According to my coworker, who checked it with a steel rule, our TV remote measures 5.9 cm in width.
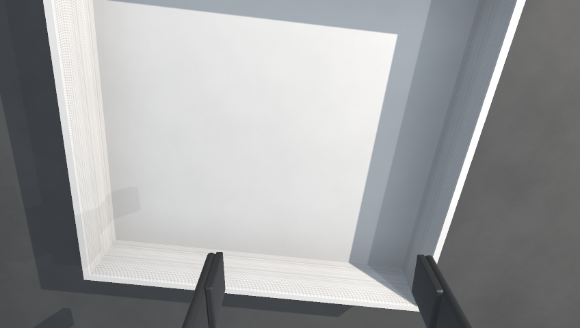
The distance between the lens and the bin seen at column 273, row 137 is 29.7 cm.
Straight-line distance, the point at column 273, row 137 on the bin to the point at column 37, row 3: 18.9 cm.
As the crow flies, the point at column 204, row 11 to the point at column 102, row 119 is 11.4 cm.
